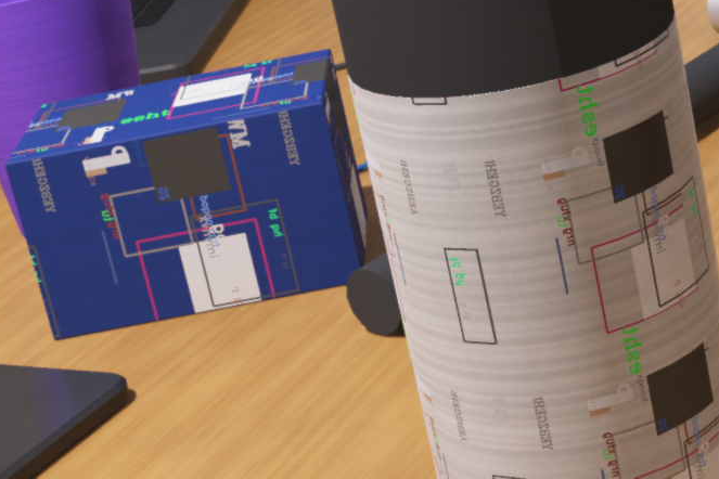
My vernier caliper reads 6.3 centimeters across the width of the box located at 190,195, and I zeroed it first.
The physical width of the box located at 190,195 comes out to 6.3 centimeters.
